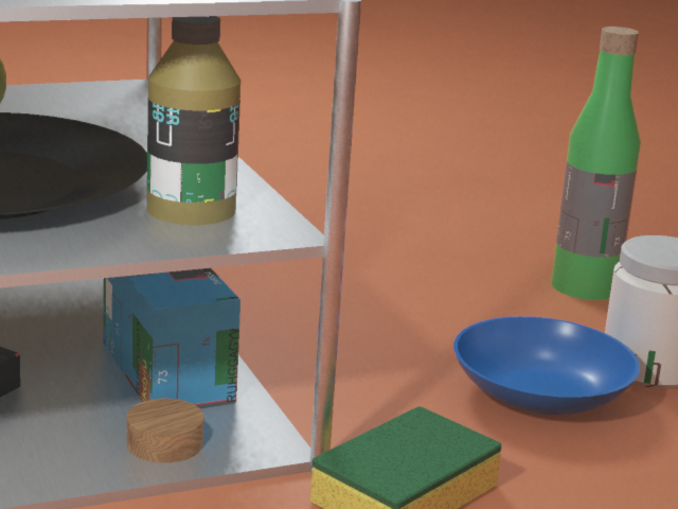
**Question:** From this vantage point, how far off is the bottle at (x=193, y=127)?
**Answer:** 0.848 m

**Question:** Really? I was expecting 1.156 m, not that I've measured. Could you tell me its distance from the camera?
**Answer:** 0.848 m

